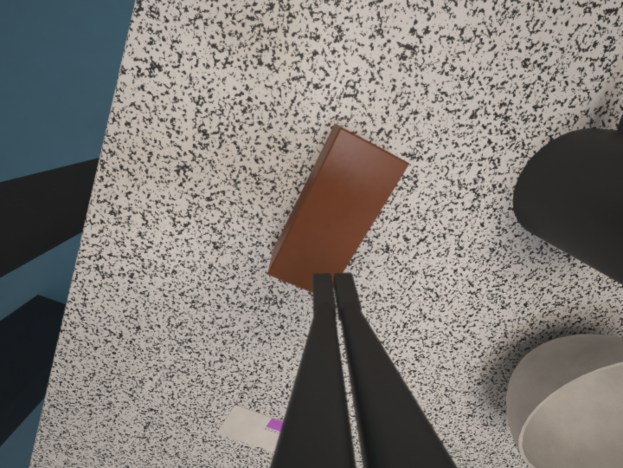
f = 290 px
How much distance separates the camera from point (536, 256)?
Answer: 25.4 centimeters
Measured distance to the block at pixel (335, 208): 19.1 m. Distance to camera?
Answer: 19.1 m can't be right. It looks like about 19.1 centimeters.
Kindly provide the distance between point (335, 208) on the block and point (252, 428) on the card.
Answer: 29.2 centimeters
